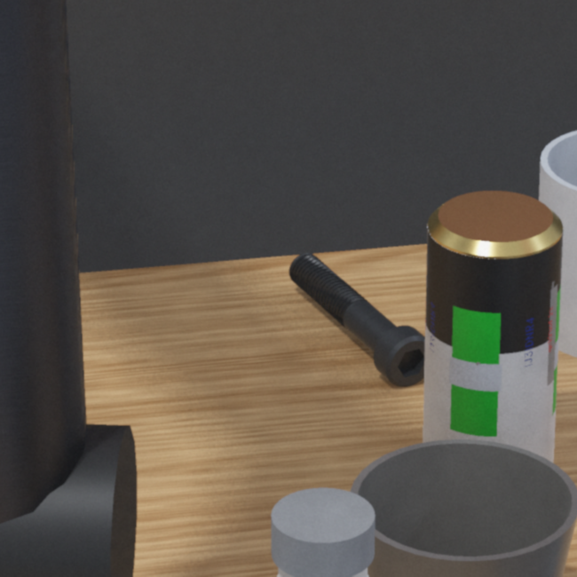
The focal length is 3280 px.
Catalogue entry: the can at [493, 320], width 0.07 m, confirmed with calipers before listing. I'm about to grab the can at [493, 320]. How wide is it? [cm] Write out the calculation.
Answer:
Physical size ≈ 7.0 cm (your figure)
No estimate is needed, so the answer is 7.0 cm.
